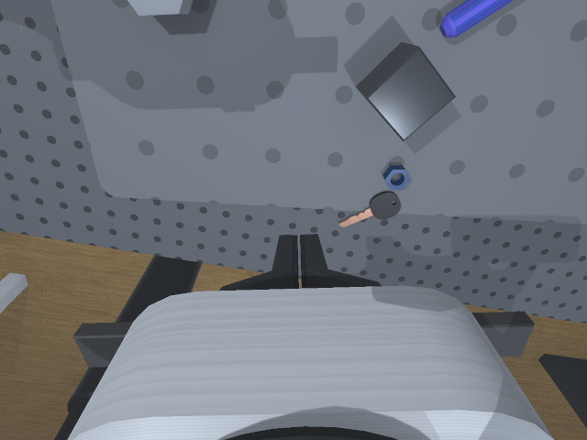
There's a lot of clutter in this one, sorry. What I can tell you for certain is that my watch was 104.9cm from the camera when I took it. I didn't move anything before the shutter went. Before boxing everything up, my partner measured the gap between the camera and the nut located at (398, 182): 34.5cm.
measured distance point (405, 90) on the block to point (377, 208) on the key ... 14cm
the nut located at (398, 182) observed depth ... 34.5cm
